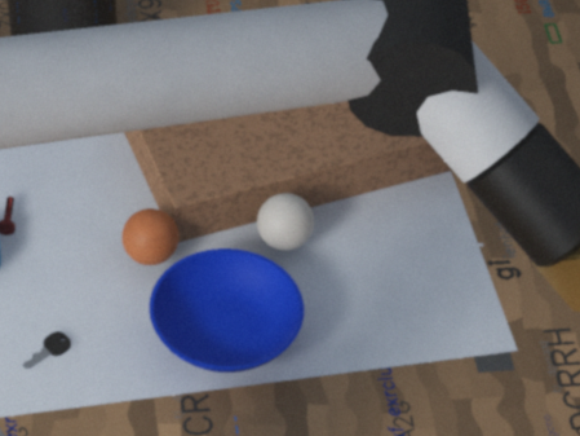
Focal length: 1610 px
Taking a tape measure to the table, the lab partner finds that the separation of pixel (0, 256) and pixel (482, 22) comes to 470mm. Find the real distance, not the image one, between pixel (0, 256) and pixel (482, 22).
From what you told me, 470mm.

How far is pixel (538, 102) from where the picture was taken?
1323mm from the camera.

